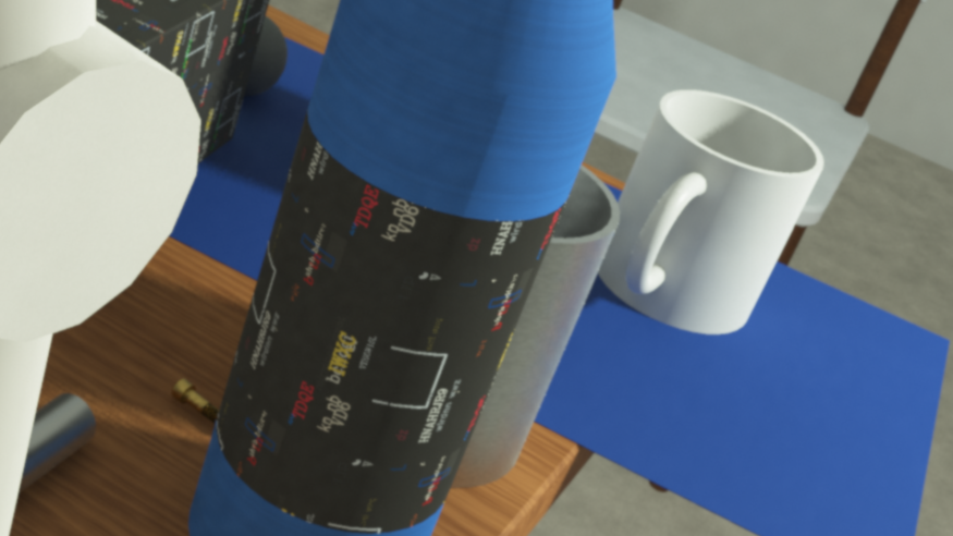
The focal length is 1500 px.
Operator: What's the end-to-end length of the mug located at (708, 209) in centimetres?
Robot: 11.3 centimetres
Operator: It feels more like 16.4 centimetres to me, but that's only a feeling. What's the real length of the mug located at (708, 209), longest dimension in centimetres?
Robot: 11.3 centimetres
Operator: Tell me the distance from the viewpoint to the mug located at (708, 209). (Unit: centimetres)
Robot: 64.5 centimetres
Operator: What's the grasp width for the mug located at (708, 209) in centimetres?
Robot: 7.3 centimetres
